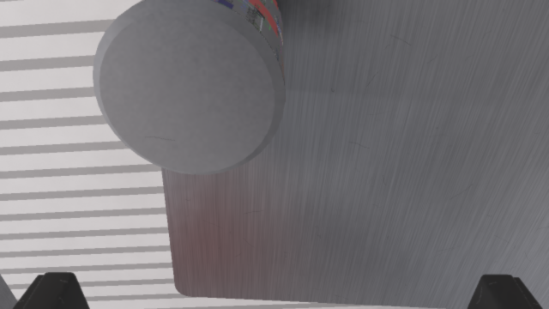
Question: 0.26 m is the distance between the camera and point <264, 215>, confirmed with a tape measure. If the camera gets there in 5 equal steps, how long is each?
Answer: It works out to 0.052 m.

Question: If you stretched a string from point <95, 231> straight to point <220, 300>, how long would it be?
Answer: It comes to 0.111 m.

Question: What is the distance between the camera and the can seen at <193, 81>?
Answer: The camera is 0.116 m from the can seen at <193, 81>.

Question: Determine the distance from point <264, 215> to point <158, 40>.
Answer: It comes to 0.17 m.

